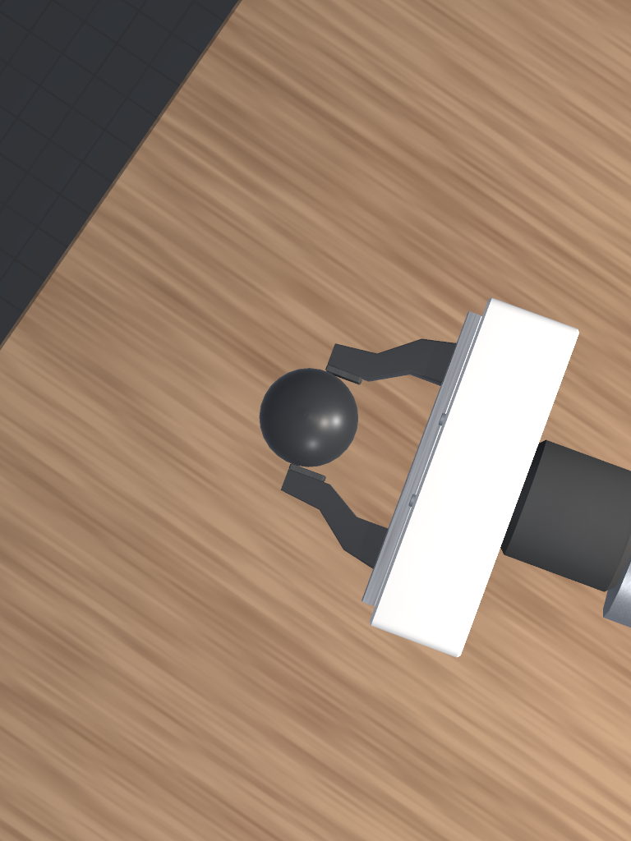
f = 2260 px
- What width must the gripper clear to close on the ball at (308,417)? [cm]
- 3.9 centimetres.
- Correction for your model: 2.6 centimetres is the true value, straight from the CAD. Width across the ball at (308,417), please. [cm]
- 2.6 centimetres.
